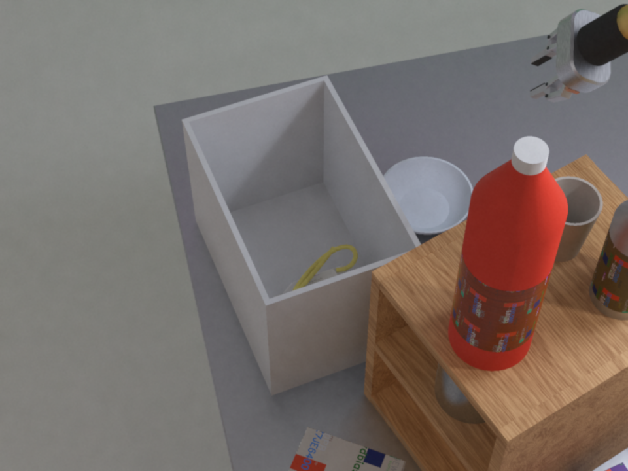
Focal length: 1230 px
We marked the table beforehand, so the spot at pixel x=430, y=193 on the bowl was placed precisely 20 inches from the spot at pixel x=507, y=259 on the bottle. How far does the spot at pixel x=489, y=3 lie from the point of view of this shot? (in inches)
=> 87.8 inches
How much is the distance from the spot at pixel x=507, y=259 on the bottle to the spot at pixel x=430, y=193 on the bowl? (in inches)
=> 20 inches
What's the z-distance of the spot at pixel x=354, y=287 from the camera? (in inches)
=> 44 inches
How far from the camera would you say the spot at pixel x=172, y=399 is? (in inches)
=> 69.7 inches
